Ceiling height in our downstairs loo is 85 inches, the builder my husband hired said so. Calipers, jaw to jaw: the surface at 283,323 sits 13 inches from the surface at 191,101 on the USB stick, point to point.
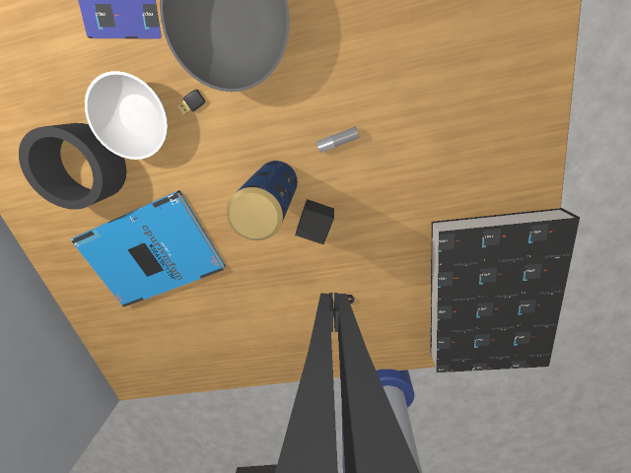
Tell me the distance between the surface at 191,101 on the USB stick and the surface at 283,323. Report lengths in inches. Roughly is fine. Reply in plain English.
The direct distance between the surface at 191,101 on the USB stick and the surface at 283,323 works out to 13 inches.

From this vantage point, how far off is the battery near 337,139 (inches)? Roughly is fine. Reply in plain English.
The range from the camera to the battery near 337,139 is 14 inches.

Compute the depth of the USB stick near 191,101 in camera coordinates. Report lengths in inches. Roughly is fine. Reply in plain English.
The camera sees the USB stick near 191,101 at a depth of 14 inches.

